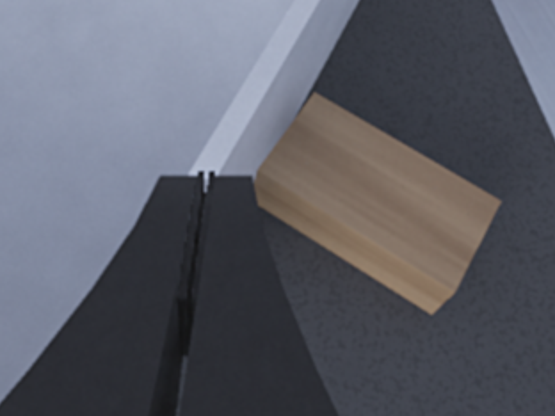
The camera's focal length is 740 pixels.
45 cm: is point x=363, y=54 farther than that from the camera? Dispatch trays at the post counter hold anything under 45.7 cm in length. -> Nope.
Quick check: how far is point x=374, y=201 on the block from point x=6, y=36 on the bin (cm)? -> 16.4 cm
